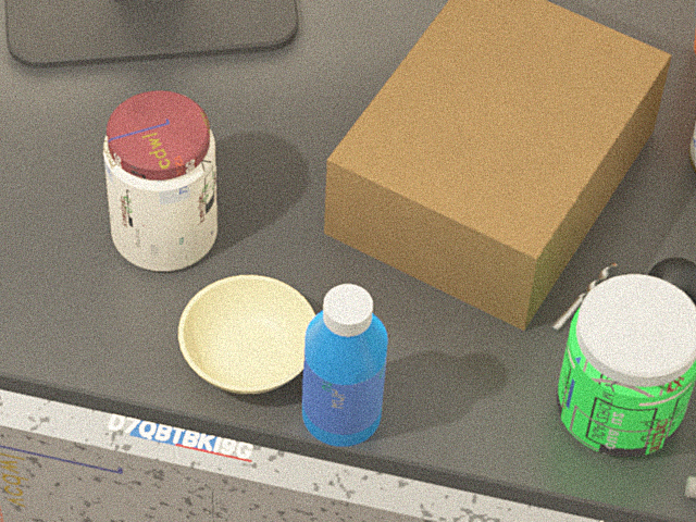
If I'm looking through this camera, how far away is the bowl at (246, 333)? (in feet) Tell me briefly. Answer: Close to 4.6 ft.
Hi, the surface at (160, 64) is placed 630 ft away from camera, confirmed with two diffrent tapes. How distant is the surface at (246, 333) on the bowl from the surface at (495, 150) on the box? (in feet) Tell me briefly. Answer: Estimated: 0.7 ft.
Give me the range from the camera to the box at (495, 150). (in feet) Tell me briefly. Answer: Roughly 4.6 ft.
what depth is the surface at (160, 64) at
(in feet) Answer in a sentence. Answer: I think there's been a mix-up: it looks like 5.1 ft, not 630 ft.
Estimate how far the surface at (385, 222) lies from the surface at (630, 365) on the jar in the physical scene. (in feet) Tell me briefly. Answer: About 0.7 ft.
